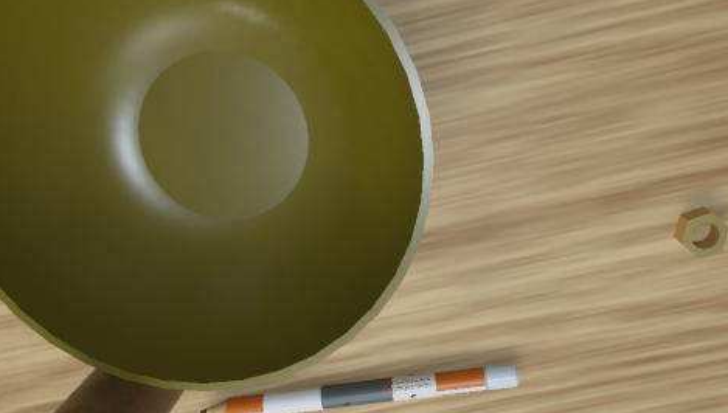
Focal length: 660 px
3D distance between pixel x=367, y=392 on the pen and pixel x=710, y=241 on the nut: 5.8 in.
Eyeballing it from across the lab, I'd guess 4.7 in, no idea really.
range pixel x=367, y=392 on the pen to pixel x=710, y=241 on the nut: 5.8 in.
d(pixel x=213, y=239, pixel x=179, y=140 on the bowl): 1.6 in.
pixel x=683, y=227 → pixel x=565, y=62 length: 3 in.
